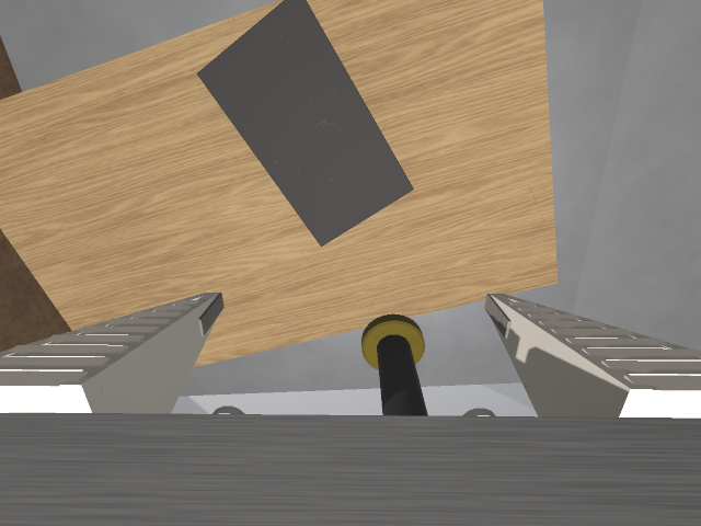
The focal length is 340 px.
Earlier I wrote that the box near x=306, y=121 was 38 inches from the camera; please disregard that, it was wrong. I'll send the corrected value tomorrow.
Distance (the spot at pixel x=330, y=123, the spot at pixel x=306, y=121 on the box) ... 1 inch
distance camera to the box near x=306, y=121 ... 13.8 inches
